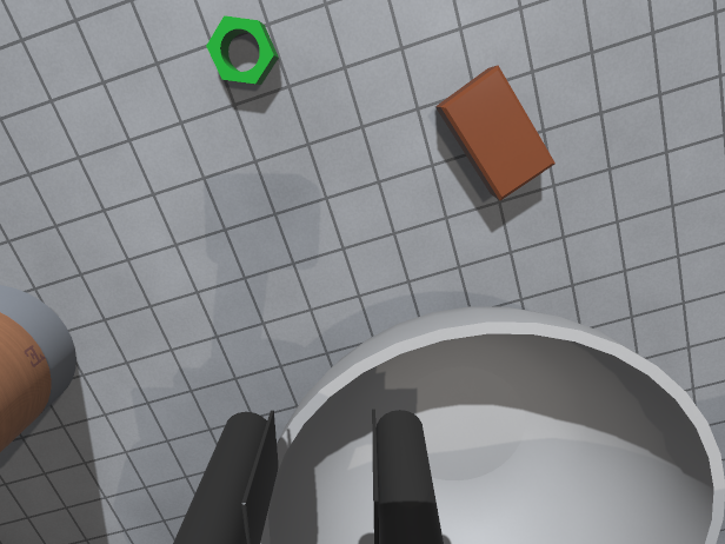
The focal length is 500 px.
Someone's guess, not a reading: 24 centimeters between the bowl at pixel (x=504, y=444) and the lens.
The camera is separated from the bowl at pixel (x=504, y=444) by 18 centimeters.
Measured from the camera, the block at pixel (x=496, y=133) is 14 centimeters away.
